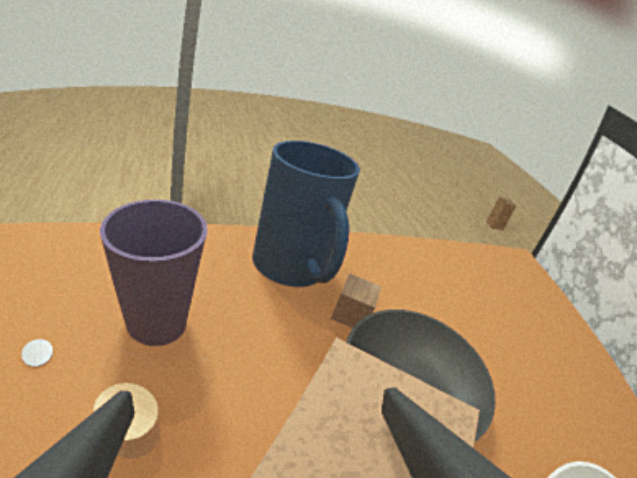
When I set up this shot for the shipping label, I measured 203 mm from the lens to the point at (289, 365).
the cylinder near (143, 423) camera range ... 132 mm
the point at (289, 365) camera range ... 203 mm
